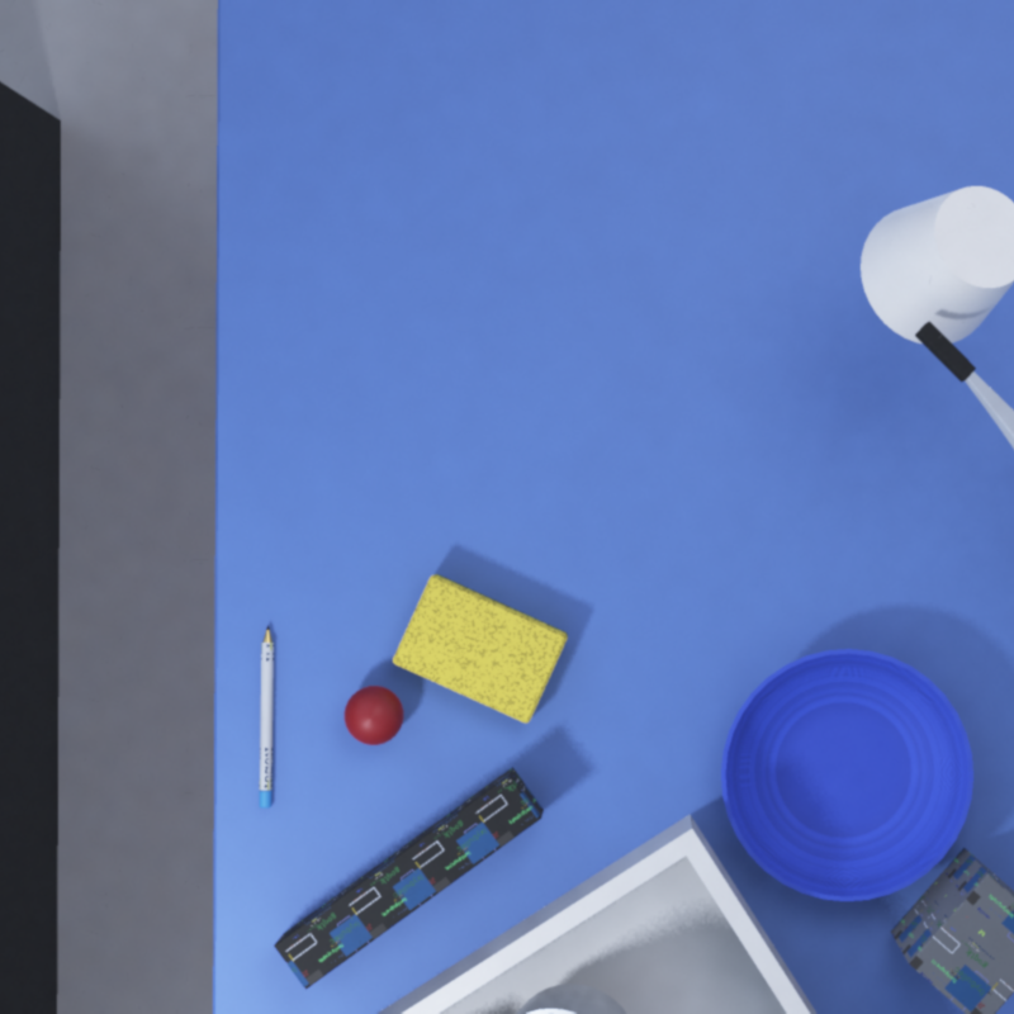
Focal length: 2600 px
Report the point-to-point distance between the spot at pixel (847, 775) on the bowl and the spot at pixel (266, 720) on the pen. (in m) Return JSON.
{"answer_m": 0.39}
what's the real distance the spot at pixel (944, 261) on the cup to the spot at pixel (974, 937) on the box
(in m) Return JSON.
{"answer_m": 0.44}
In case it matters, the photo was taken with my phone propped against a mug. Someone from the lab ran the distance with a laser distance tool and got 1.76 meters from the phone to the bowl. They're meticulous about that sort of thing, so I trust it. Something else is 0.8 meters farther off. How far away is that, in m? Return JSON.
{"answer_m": 2.56}
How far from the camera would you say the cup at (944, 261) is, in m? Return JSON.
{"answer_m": 1.49}
